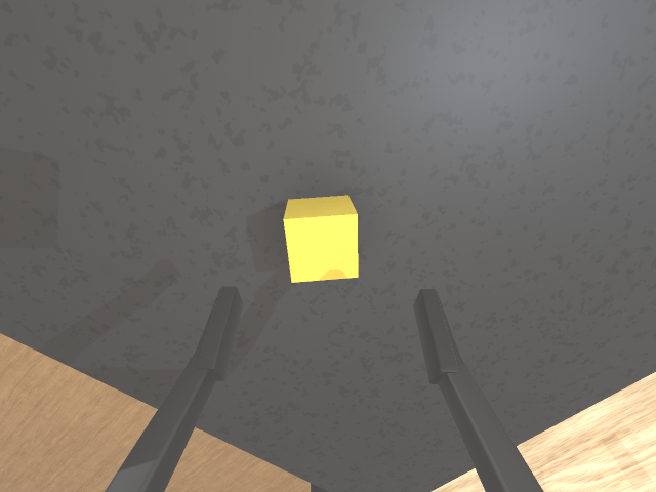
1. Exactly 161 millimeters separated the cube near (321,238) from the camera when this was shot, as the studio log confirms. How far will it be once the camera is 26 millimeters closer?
135 millimeters.
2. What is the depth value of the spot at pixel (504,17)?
Roughly 156 millimeters.
